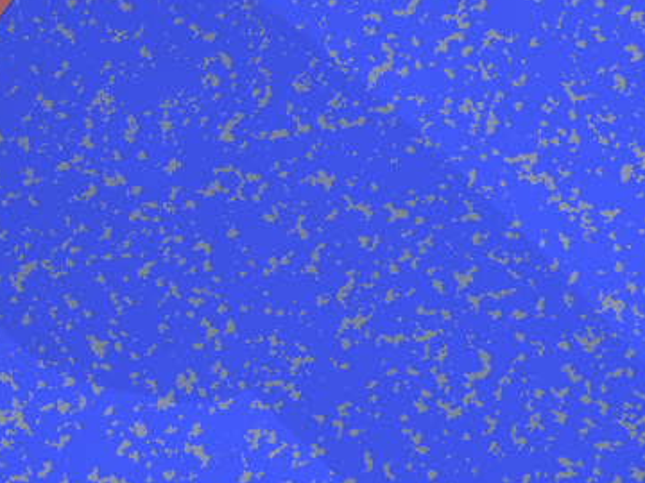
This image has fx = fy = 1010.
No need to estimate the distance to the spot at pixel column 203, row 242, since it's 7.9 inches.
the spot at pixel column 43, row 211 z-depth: 8.2 inches.
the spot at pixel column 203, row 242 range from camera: 7.9 inches.
